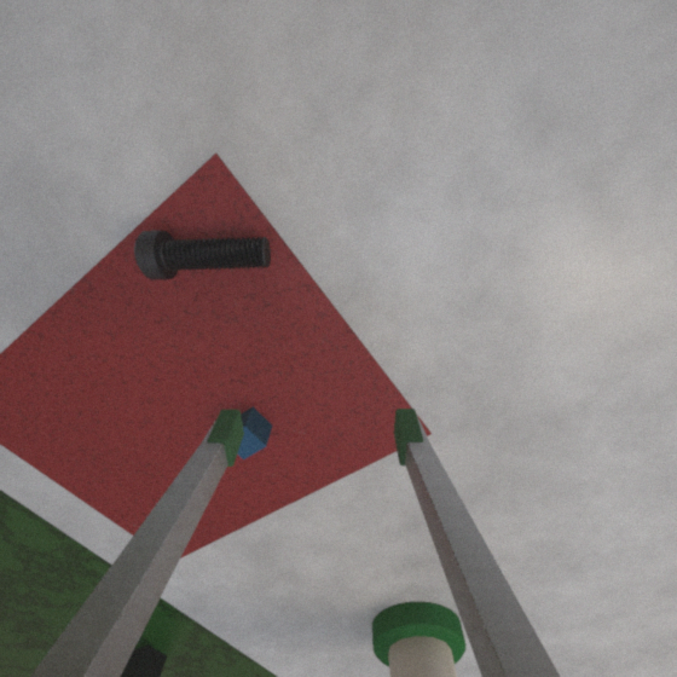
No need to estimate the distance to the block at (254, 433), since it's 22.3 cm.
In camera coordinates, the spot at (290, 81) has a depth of 15.8 cm.
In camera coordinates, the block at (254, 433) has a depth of 22.3 cm.
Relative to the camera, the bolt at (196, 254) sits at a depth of 17.3 cm.
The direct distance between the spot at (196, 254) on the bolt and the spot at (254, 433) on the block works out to 11.5 cm.
